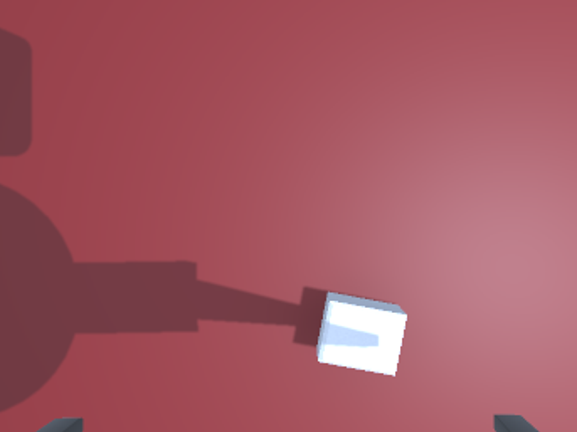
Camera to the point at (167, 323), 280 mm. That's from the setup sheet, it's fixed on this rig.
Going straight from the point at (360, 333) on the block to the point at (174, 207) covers 122 mm.
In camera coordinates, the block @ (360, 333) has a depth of 245 mm.
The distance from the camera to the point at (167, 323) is 280 mm.
